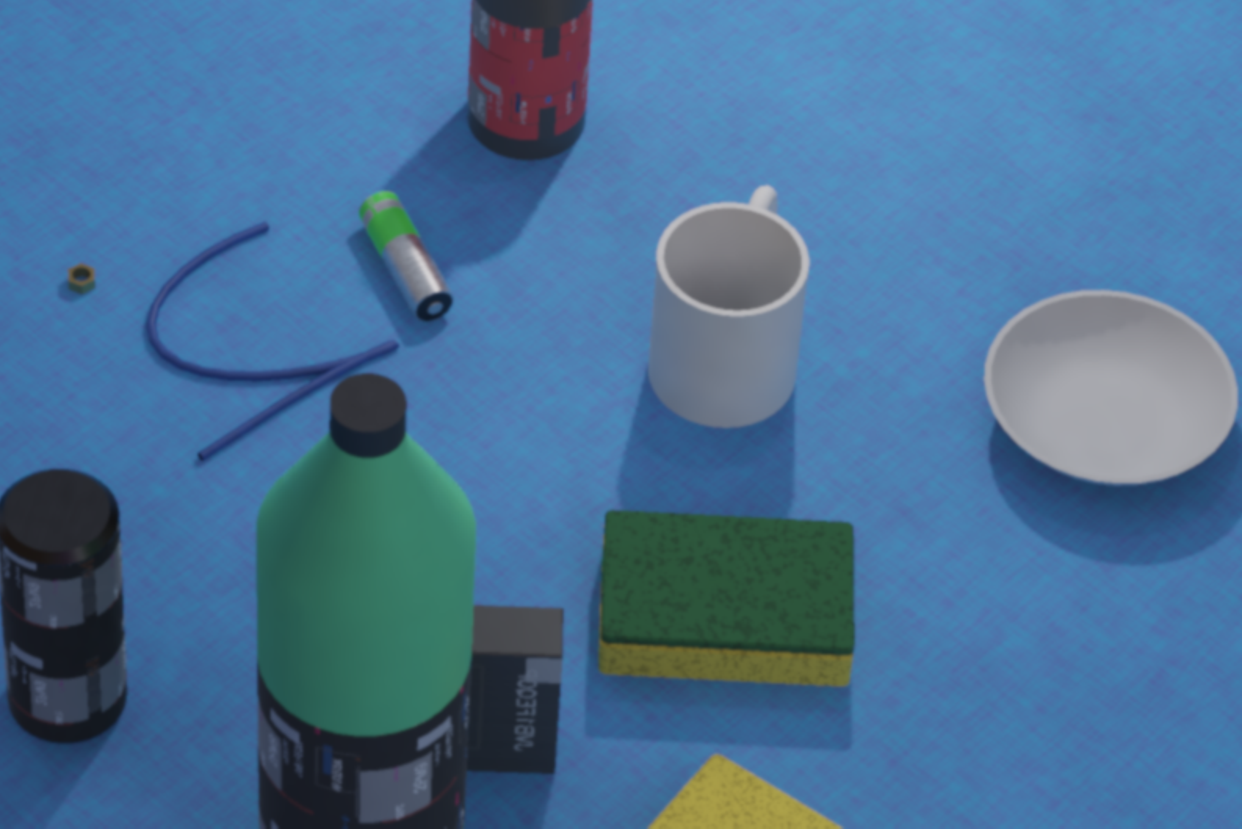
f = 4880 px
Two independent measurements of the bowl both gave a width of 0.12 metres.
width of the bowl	0.12 metres
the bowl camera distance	2.36 metres
